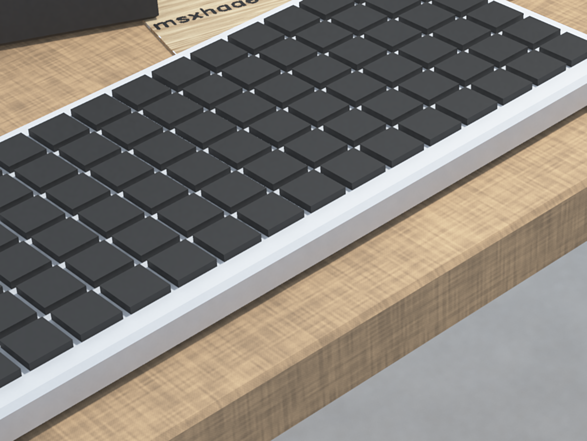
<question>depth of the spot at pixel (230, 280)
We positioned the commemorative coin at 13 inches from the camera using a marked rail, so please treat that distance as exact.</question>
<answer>21 inches</answer>
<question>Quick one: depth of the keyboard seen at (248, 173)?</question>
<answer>22.8 inches</answer>
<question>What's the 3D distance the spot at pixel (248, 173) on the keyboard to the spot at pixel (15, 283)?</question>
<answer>3.7 inches</answer>
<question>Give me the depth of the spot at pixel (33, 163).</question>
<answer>23.2 inches</answer>
